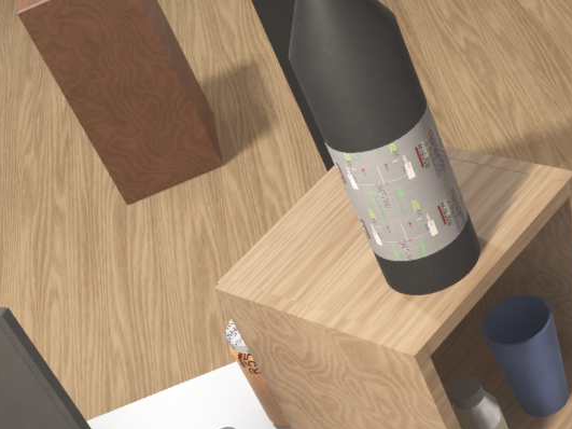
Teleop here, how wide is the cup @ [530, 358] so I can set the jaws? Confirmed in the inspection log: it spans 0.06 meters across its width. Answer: 0.06 meters
